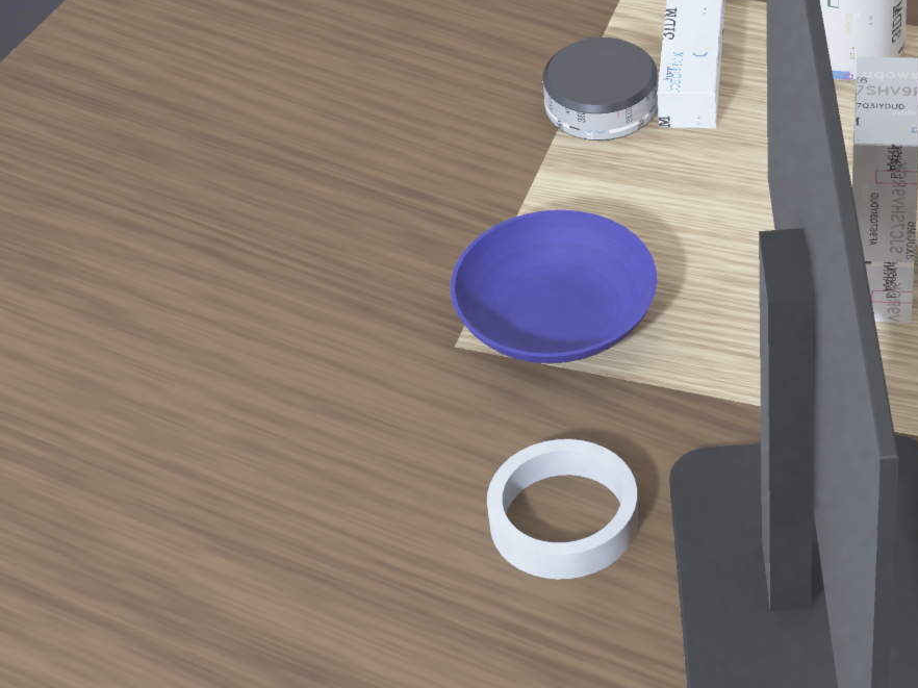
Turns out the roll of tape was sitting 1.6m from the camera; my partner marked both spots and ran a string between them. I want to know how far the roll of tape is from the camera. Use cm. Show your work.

Depth = 160.0 cm, as given
Answer: 160.0 cm
